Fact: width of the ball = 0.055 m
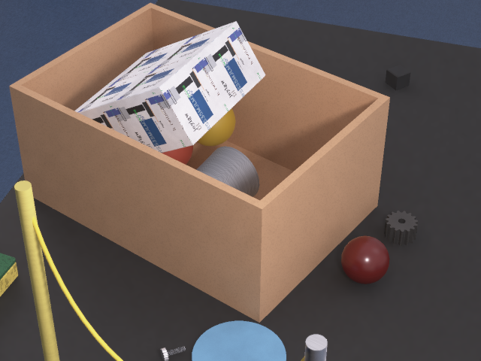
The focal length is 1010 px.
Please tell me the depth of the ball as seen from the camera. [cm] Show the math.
True span = 5.5 cm (as stated)
Edge pixels: (341, 260), (388, 260)
Span in the image = 388 − 341 = 47 px
Distance from the camera = focal length × true span ÷ span in the image = 1010 × 5.5 ÷ 47 = 118.2 cm
